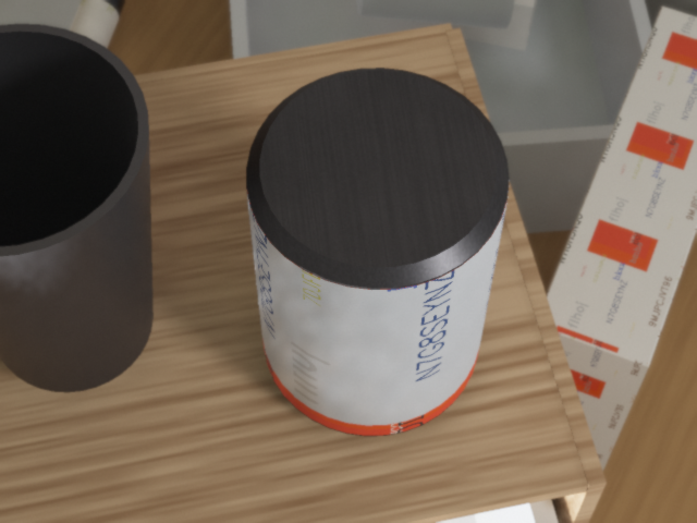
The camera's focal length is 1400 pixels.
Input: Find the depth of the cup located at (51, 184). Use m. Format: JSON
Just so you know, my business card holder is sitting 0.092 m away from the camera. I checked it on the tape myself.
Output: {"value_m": 0.467}
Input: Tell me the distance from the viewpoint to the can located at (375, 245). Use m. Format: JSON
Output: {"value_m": 0.377}
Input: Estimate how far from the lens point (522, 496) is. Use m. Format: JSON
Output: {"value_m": 0.458}
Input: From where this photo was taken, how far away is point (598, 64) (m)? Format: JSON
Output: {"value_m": 1.128}
